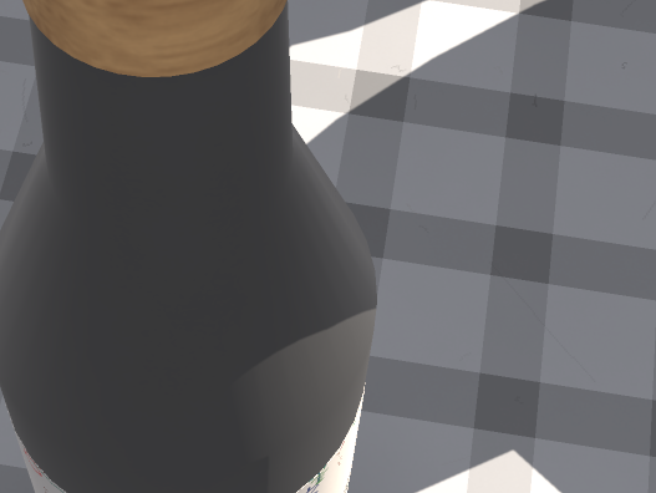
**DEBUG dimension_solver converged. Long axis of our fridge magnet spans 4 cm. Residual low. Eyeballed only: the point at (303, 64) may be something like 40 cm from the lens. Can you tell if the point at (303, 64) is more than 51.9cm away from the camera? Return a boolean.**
false

